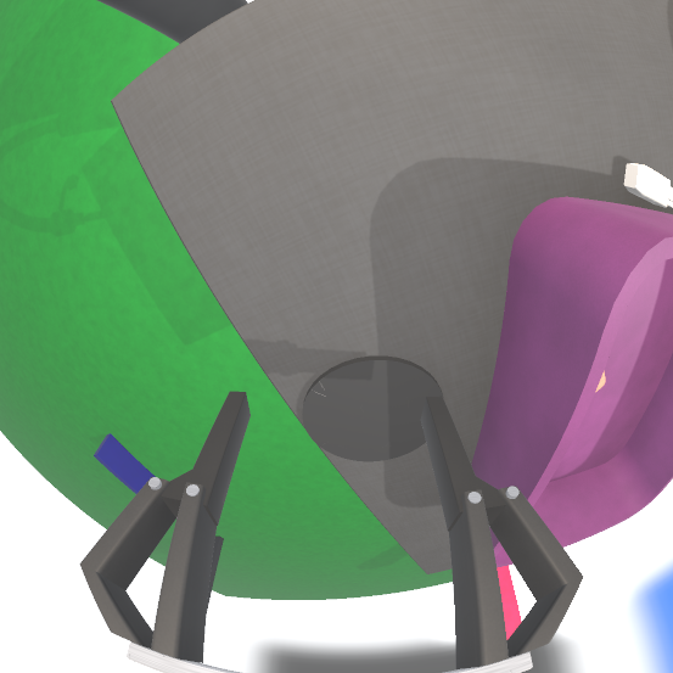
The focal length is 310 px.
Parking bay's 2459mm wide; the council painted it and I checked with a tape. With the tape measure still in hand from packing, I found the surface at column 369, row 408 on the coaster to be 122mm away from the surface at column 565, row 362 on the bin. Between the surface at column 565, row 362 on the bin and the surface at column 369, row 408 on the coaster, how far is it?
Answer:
122mm
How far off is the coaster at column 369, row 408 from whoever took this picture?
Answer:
196mm
